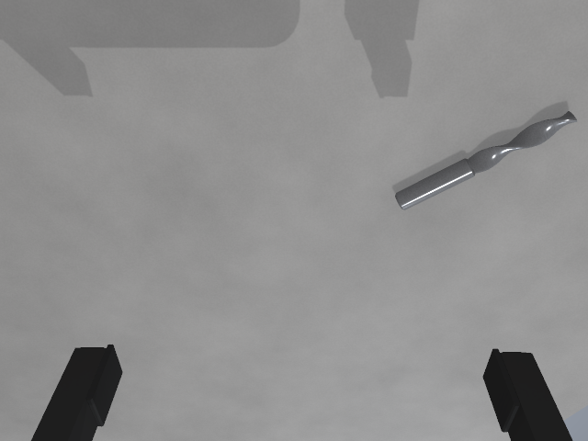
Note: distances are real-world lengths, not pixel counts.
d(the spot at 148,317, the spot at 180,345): 2.8 cm
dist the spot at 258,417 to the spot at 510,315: 17.7 cm
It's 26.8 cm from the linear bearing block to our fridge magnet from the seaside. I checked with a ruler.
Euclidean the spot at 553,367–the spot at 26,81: 31.5 cm
